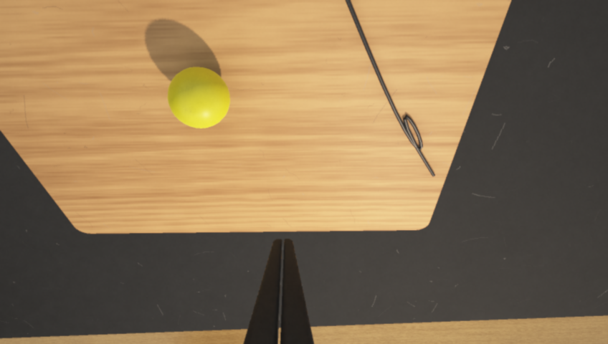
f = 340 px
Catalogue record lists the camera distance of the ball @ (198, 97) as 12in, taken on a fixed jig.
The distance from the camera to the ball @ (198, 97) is 12in.
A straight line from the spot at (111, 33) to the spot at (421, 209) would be 17in long.
